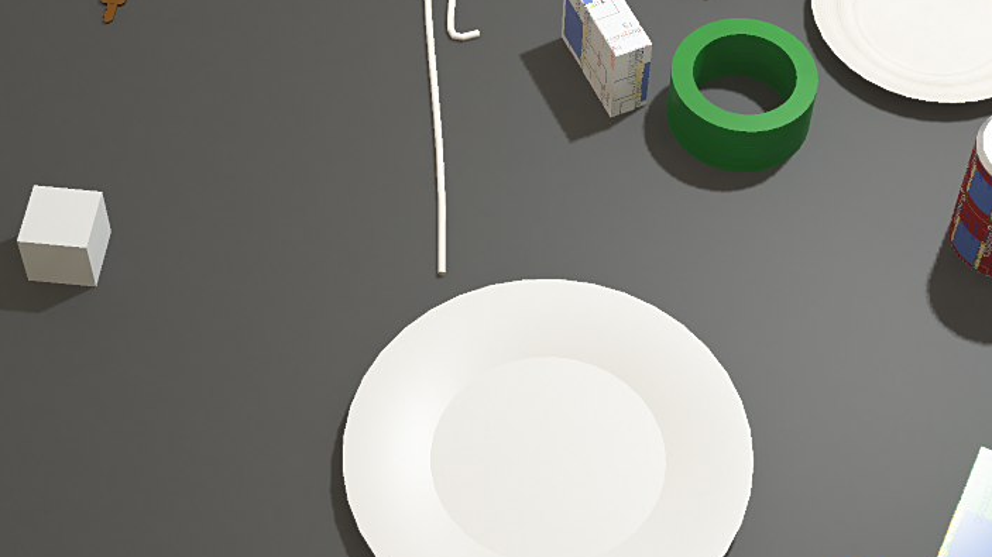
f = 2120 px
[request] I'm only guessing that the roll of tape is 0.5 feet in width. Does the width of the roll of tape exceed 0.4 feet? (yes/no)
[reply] no
